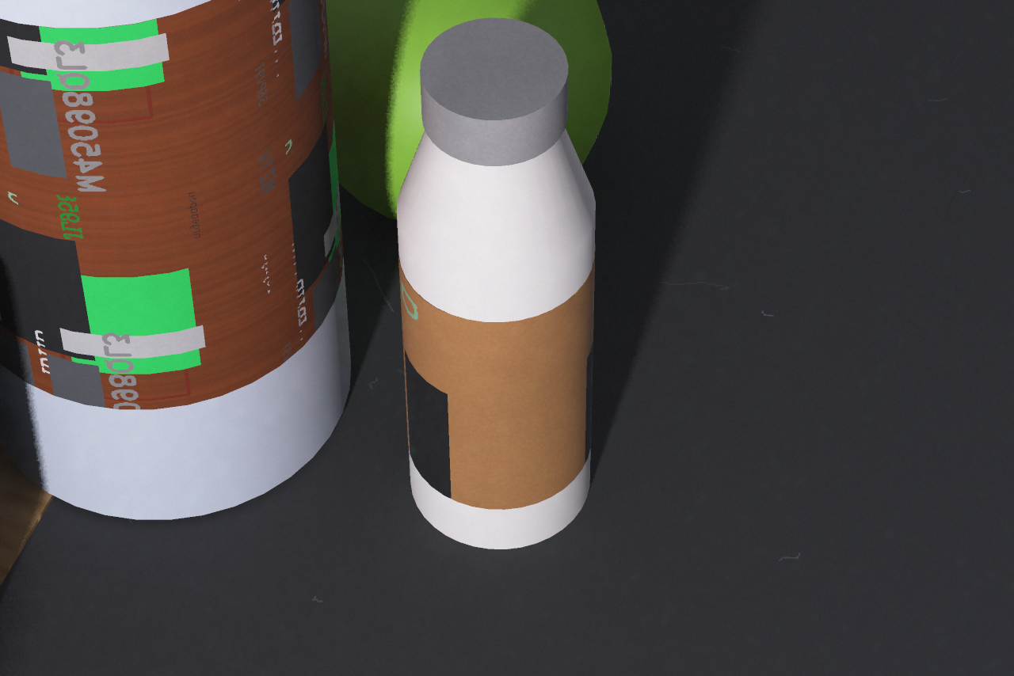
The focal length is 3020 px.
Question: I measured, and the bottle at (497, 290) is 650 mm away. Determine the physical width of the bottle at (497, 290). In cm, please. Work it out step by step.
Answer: Distance = 65.0 cm (from the question)
Edge pixels: (400, 283), (593, 283)
Size in the image = 593 - 400 = 193 px
Actual size = distance * size in the image / focal length = 65.0 * 193 / 3020 = 4.2 cm
